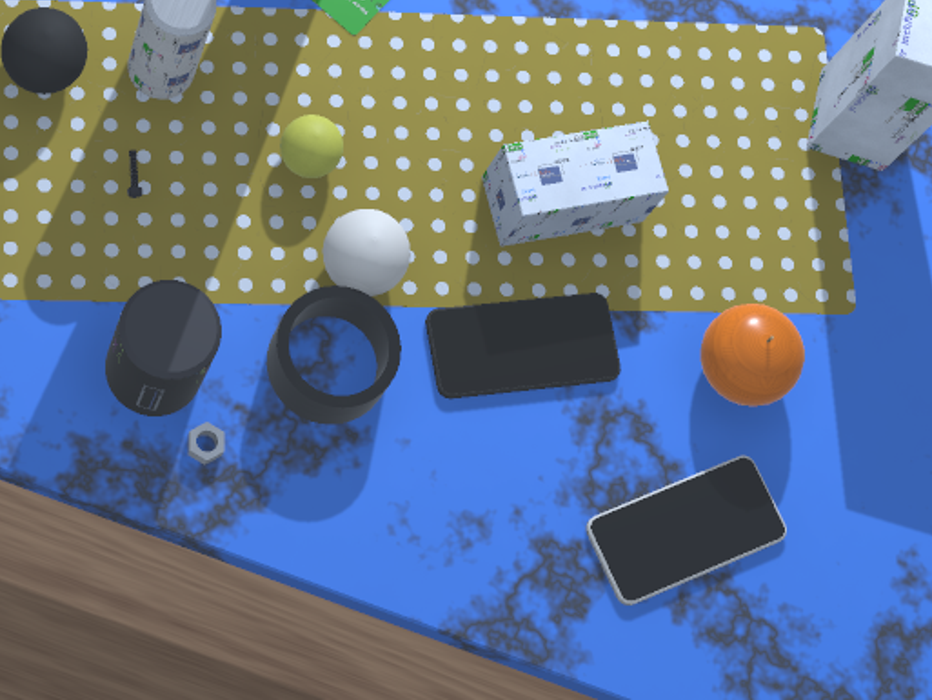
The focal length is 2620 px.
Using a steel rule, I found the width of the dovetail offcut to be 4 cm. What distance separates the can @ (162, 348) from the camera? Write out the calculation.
Actual size ≈ 7.2 cm
Edges: (116, 325), (207, 370)
Size in pixels = √((207 - 116)² + (370 - 325)²) = 102 px
Distance = focal length · actual size / size in pixels = 2620 · 7.2 / 102 = 184.9 cm
